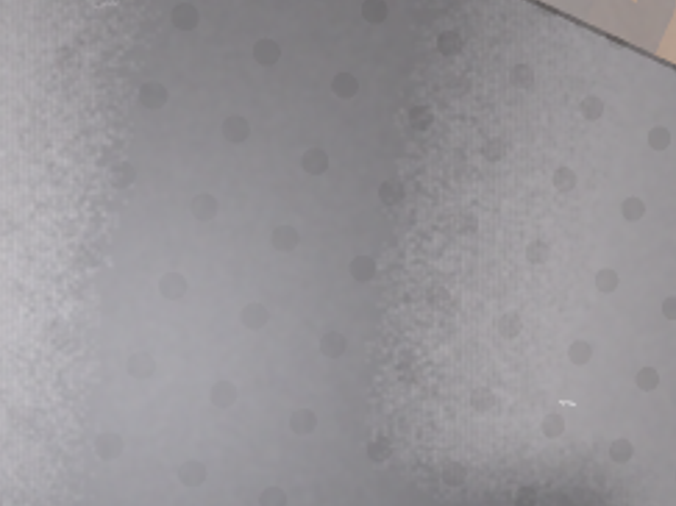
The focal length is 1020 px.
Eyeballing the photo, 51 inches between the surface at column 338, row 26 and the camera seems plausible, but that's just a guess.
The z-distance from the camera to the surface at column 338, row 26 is 8 inches.
